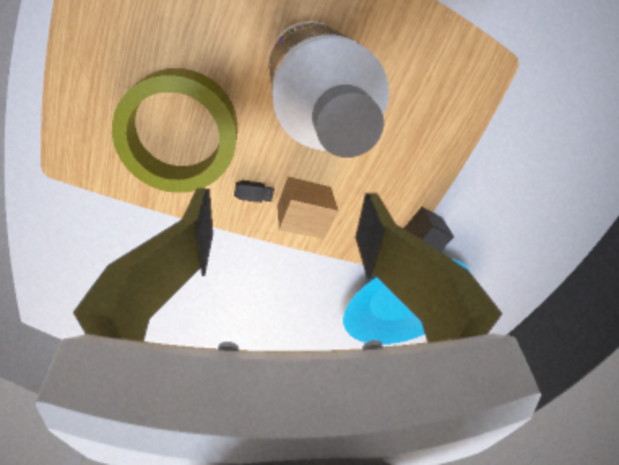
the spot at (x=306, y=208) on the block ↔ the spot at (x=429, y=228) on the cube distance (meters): 0.129
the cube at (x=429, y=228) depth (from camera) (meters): 0.325
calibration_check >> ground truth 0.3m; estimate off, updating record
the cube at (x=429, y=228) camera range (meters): 0.3
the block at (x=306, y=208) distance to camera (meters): 0.262
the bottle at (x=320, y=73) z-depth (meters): 0.134
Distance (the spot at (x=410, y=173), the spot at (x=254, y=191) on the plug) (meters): 0.137
